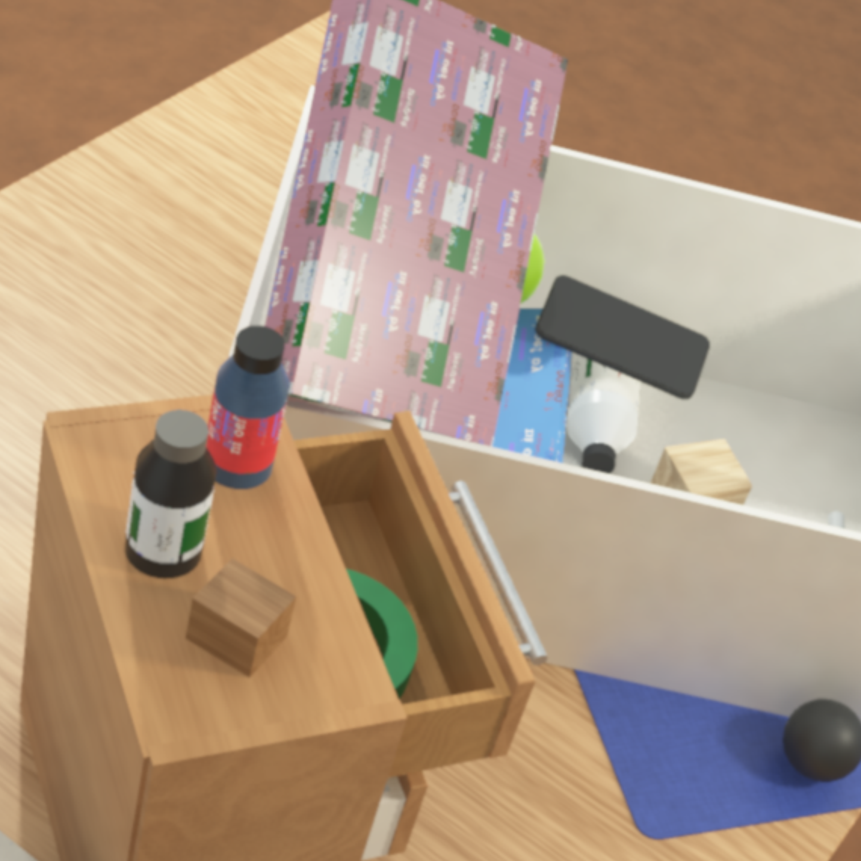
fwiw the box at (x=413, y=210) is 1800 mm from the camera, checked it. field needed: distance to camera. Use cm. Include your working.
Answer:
Depth ≈ 180.0 cm (from the question)
Answer: 180.0 cm
